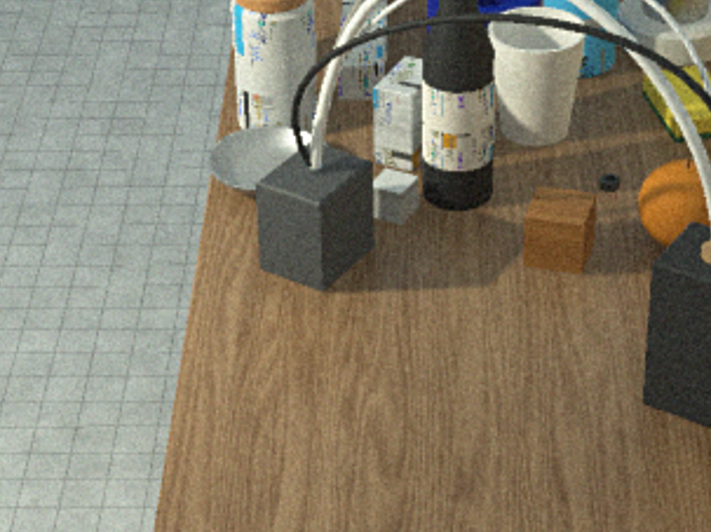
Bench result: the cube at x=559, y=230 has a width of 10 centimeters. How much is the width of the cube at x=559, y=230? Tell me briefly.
10 centimeters wide.

